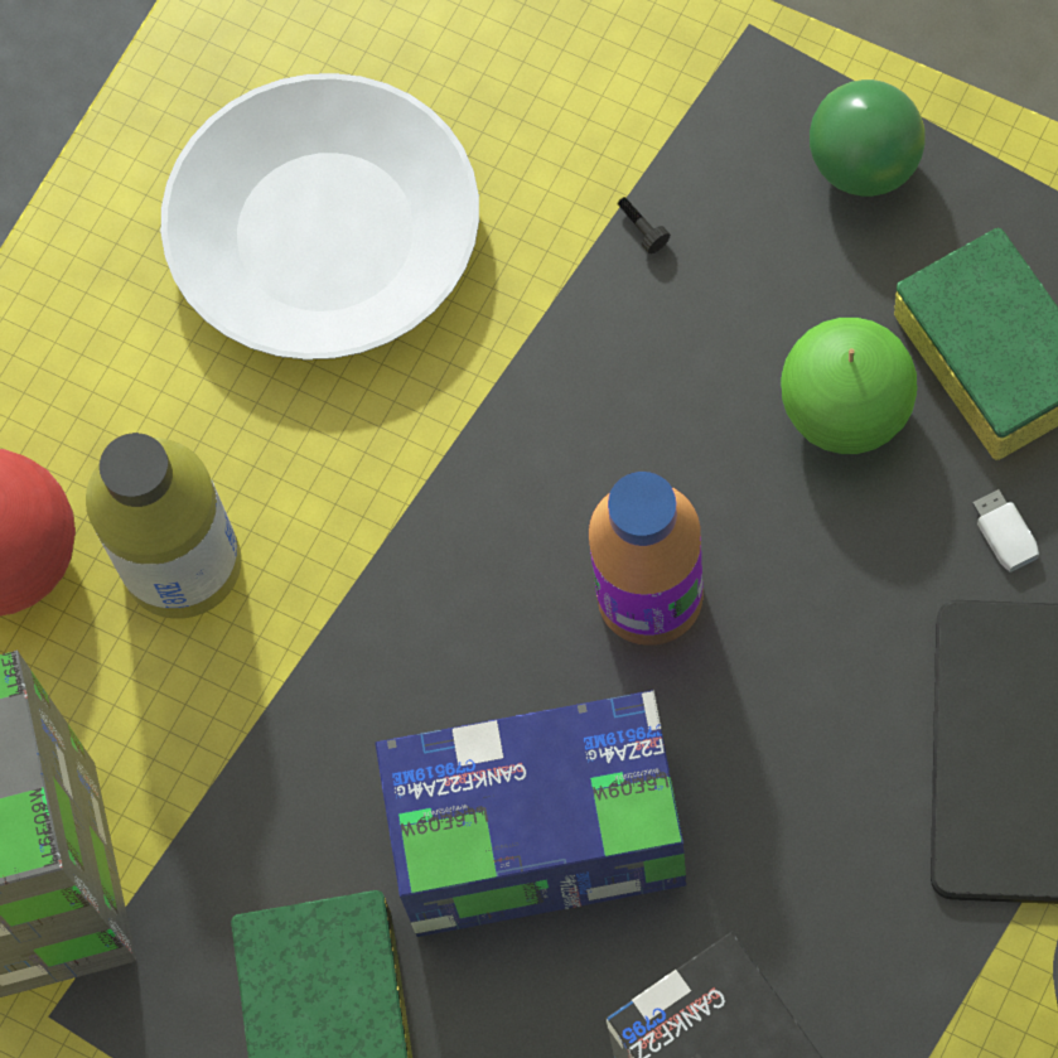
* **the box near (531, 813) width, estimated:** 12 cm
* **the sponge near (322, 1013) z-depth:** 136 cm
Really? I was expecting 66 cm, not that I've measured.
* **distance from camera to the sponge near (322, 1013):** 136 cm
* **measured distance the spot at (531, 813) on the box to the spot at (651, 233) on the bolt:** 32 cm
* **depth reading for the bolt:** 151 cm
